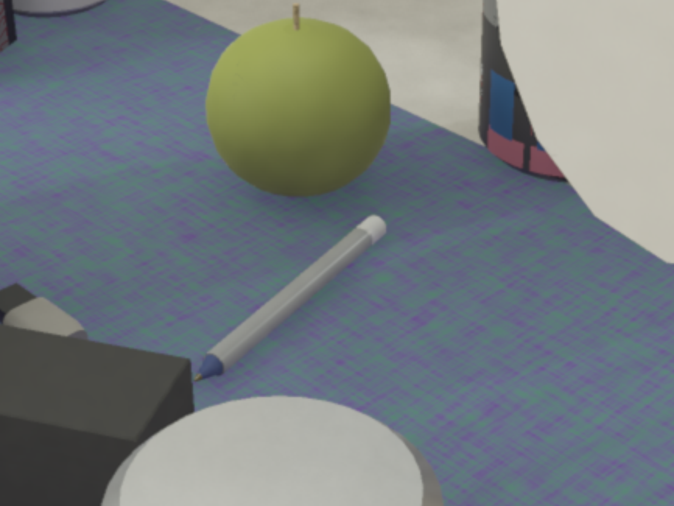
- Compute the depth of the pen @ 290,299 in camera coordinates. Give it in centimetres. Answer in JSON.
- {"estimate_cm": 57.8}
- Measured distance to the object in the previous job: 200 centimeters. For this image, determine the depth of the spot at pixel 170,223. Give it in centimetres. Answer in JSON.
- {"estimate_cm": 63.7}
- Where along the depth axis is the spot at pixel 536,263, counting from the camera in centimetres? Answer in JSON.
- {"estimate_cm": 60.9}
